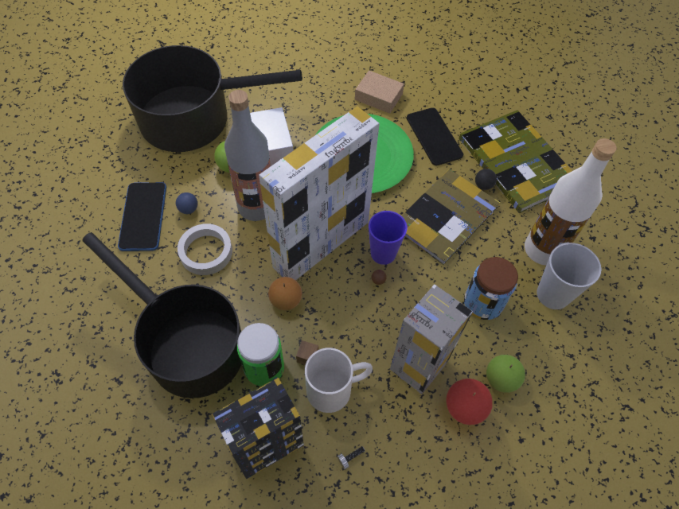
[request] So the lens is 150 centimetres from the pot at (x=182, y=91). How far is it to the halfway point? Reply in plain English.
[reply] That would be 75 centimetres.
